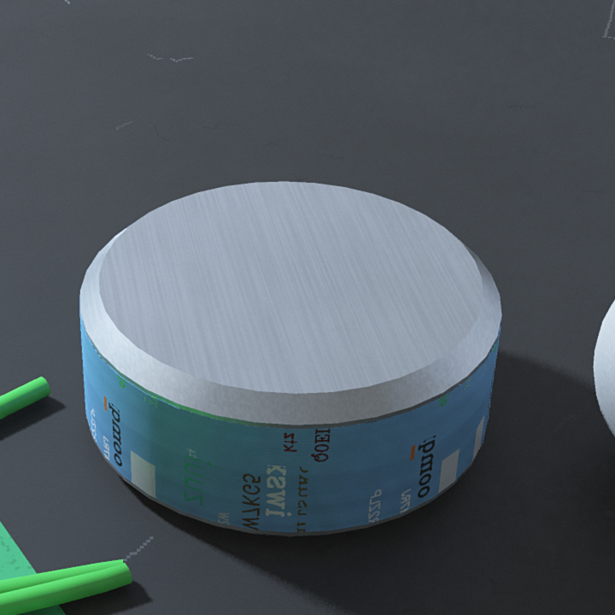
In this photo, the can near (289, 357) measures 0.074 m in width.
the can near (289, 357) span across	0.074 m
